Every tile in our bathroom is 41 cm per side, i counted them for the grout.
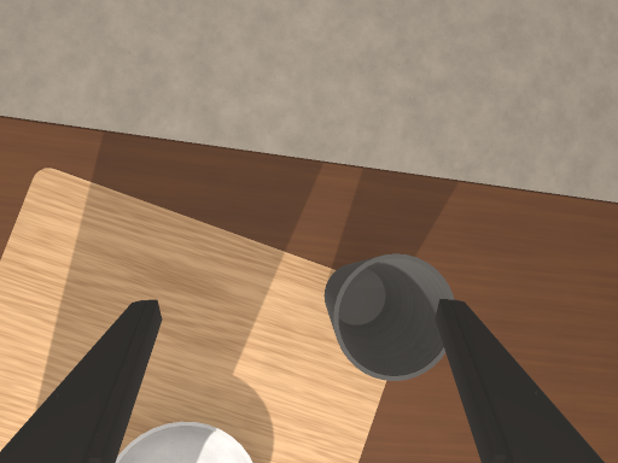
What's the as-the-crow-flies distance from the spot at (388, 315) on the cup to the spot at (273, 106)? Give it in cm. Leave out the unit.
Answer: 88
